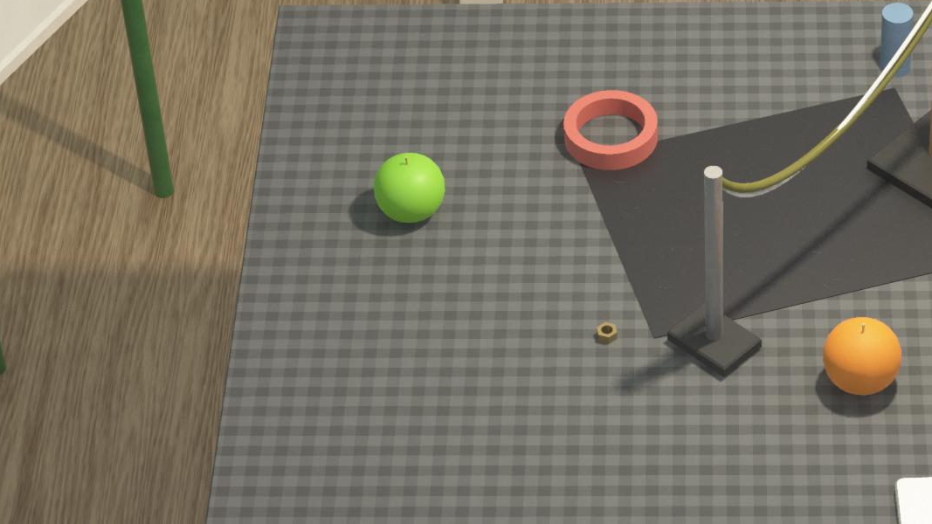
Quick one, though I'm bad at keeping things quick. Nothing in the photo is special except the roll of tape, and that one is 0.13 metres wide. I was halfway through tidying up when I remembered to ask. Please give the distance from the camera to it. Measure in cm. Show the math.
Physical size ≈ 13.0 cm, as given
Edge pixels: (564, 130), (657, 130)
Size in the image = 657 - 564 = 93 px
Focal length ≈ 3240 px
Distance = focal length * physical size / size in the image = 3240 * 13.0 / 93 = 452.9 cm
